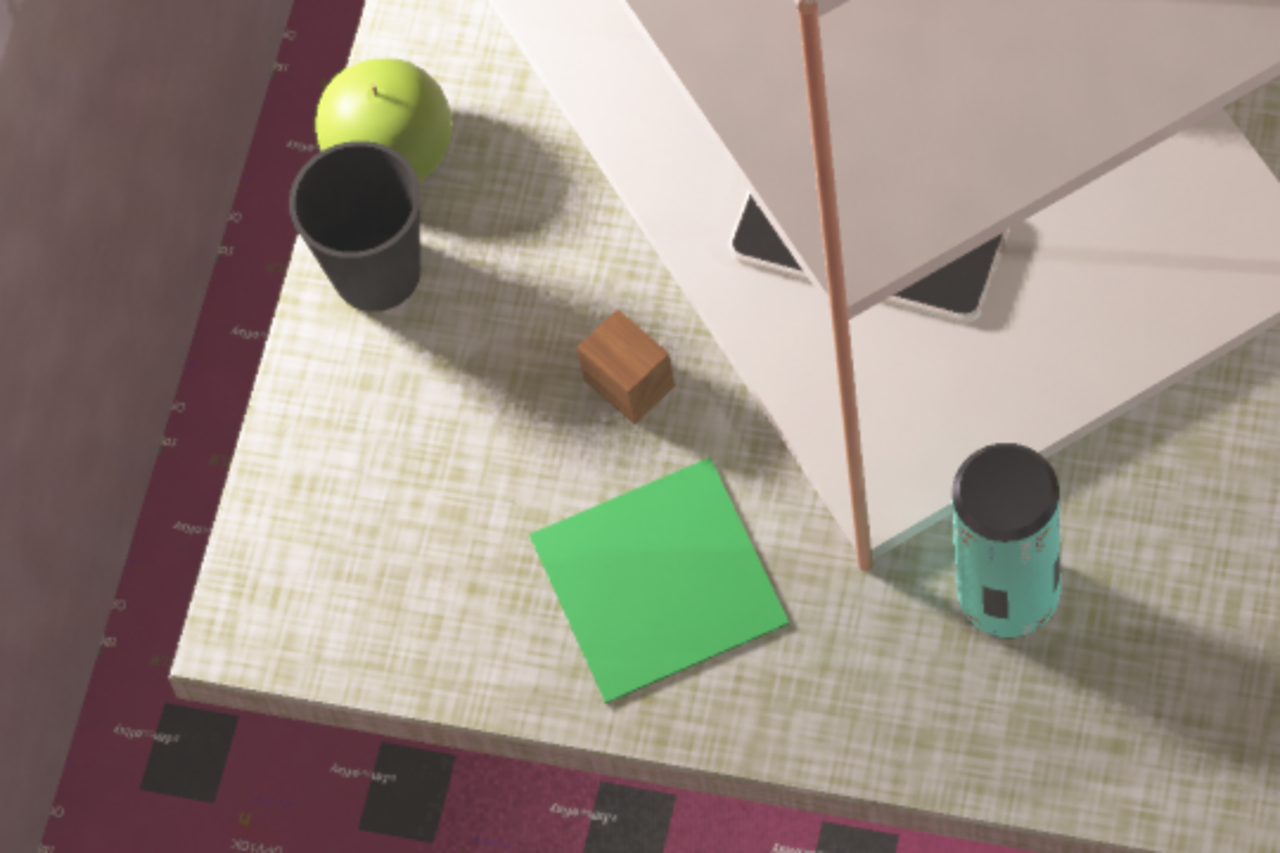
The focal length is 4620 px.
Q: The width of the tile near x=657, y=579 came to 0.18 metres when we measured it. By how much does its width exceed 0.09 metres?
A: 0.09 metres
